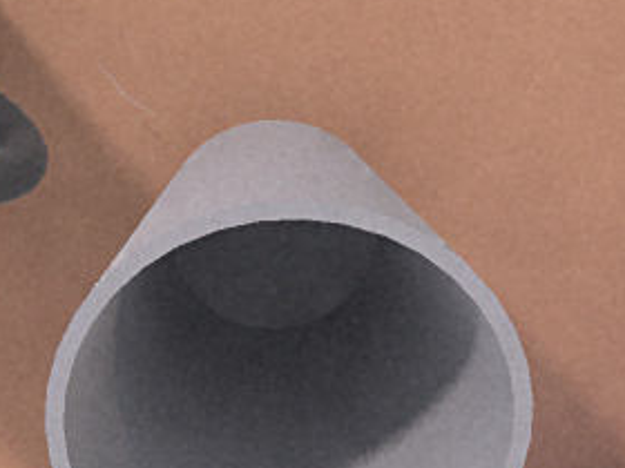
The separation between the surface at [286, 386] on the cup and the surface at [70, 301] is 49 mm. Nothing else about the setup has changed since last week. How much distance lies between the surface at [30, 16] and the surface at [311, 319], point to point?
It comes to 78 mm.

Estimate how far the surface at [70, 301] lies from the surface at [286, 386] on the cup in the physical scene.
Straight line: 49 mm.

